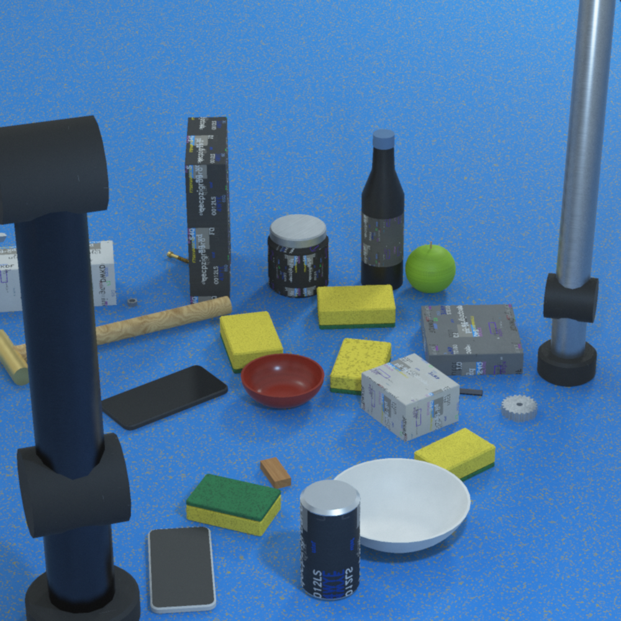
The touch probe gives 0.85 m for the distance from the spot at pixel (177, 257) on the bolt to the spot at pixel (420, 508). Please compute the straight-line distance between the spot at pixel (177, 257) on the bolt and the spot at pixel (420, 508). 0.85 m
